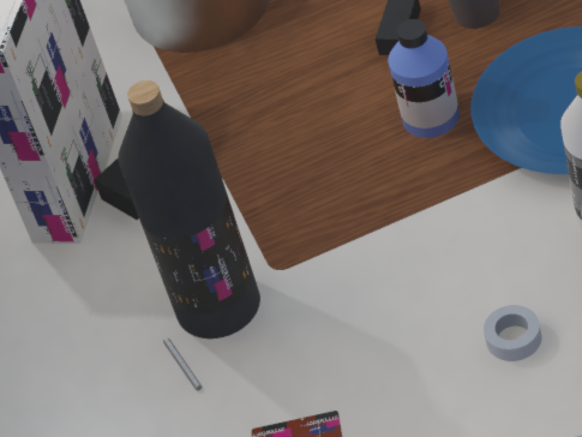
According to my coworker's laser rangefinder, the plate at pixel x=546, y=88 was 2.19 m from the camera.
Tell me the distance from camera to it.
2.19 m
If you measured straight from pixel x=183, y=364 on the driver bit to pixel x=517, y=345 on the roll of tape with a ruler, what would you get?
0.3 m
